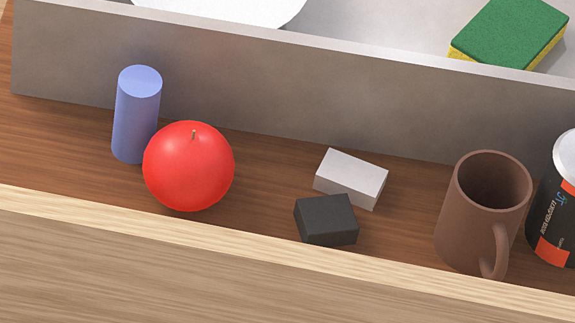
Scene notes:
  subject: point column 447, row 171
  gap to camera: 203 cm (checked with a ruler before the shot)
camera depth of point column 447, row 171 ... 203 cm
